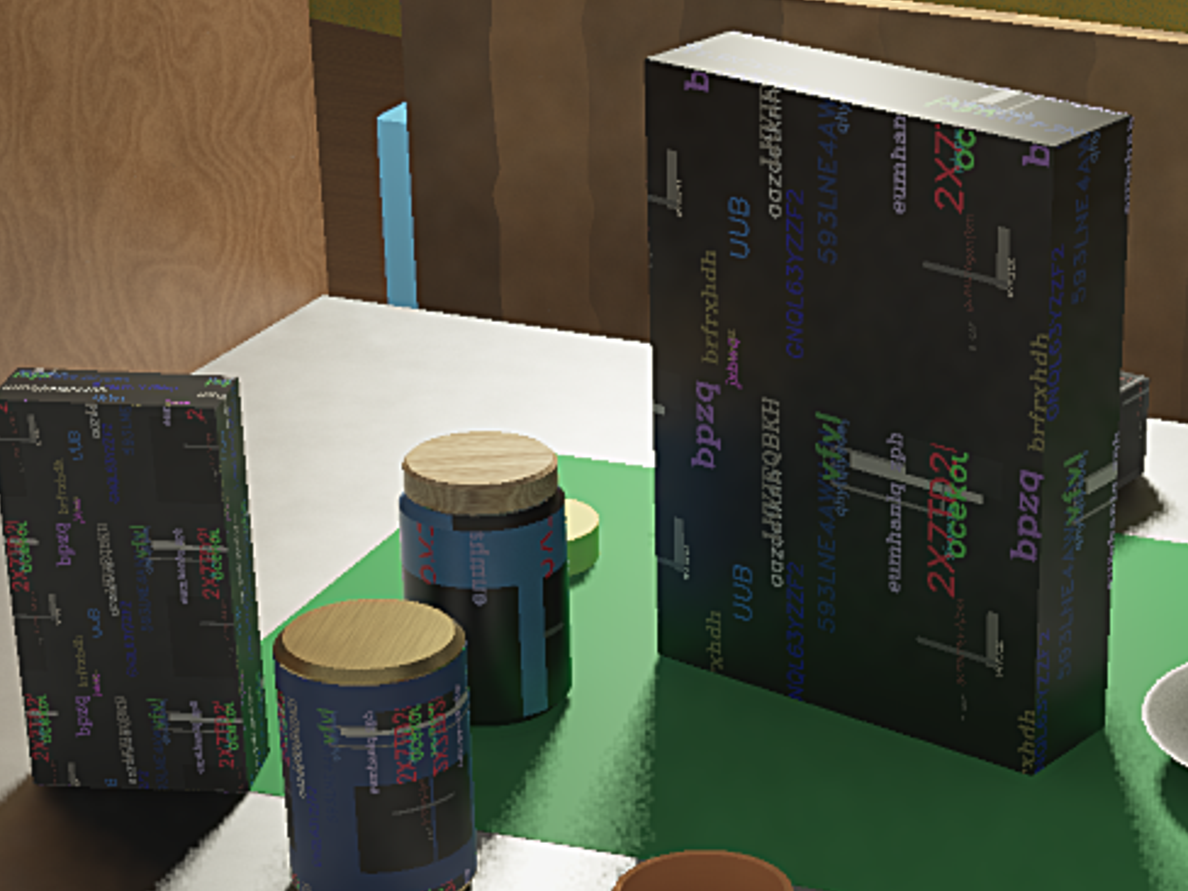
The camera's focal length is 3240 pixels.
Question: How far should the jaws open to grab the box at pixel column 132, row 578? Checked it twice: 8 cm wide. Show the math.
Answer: Real span = 8.0 cm, as given
Answer: 8.0 cm
